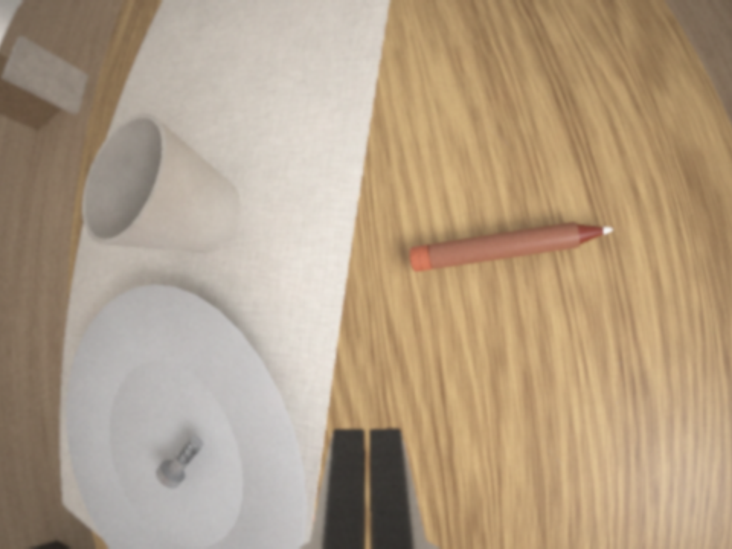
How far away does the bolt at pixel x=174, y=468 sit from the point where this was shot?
228 mm
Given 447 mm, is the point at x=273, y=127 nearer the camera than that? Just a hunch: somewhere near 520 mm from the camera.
Yes
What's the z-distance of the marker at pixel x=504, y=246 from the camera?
190 mm
